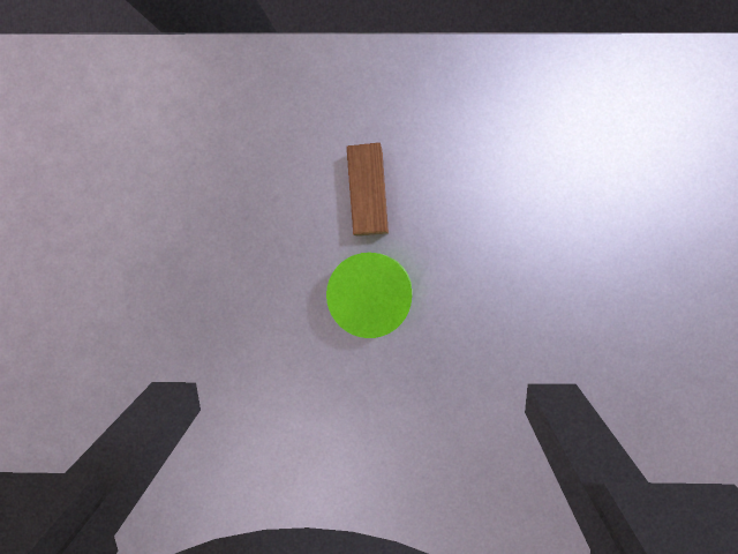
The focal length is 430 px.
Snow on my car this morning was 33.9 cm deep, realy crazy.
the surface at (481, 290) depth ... 29.8 cm
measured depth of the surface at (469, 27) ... 117.4 cm
